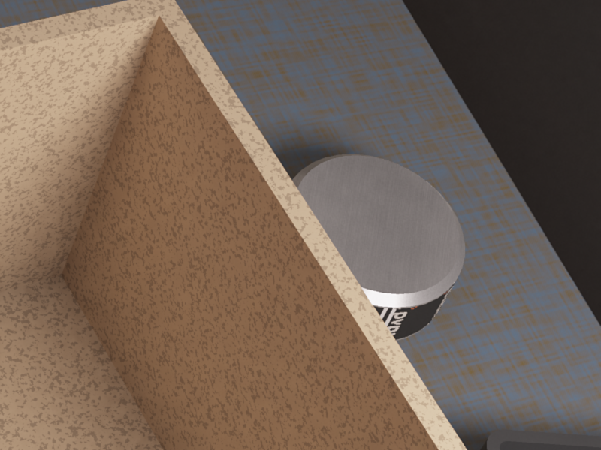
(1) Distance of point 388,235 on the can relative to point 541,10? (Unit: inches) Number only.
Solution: 8.4
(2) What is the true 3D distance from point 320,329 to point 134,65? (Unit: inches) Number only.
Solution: 5.4
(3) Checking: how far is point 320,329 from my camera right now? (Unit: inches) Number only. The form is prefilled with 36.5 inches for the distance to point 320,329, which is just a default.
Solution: 35.1
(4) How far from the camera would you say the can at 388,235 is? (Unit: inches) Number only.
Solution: 42.7
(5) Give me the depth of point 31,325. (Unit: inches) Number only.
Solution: 40.8
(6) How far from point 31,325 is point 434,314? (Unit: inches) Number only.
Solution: 7.2
